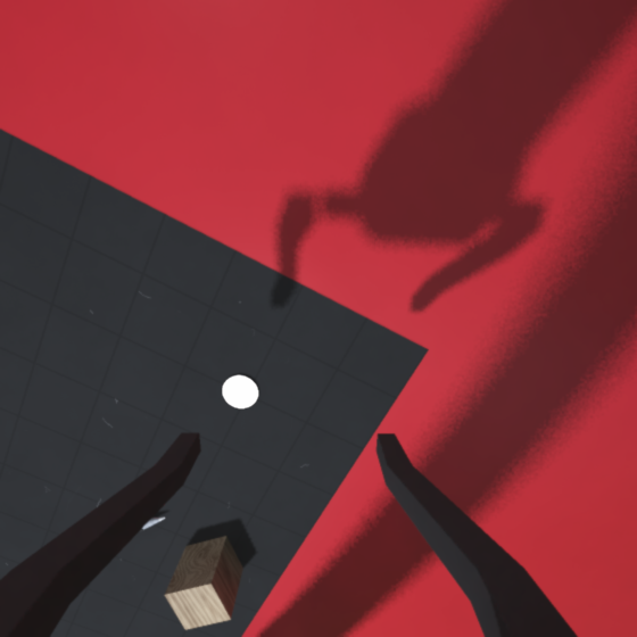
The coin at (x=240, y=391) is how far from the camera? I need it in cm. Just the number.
21.7
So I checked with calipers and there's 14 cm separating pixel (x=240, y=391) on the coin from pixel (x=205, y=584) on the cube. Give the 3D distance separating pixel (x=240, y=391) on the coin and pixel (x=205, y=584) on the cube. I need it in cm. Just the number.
14
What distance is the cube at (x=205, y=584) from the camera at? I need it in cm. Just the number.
22.4
